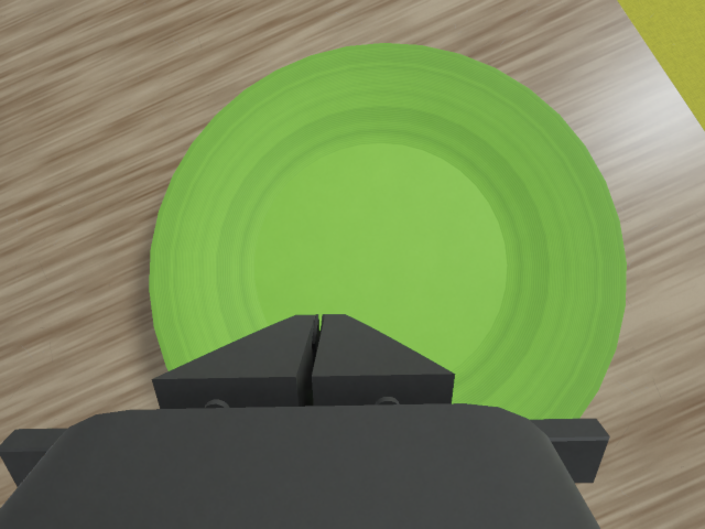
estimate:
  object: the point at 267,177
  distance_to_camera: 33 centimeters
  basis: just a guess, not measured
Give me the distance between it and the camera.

Roughly 25.1 centimeters

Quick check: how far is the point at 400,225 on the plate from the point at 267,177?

Roughly 9.1 centimeters

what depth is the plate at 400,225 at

Roughly 24.3 centimeters

